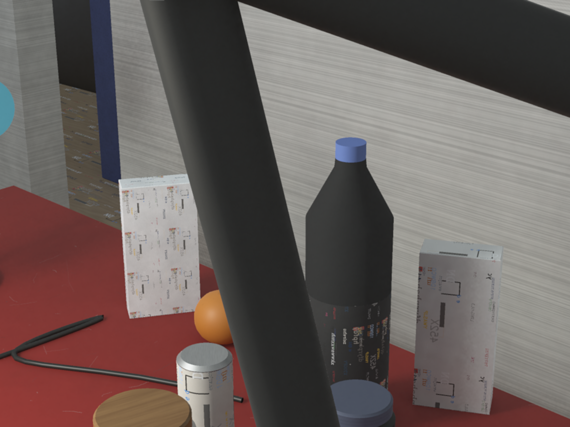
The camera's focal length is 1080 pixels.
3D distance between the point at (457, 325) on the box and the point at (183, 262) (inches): 15.4
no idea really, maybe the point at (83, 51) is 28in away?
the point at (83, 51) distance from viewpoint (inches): 194.1
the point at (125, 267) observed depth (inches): 53.8
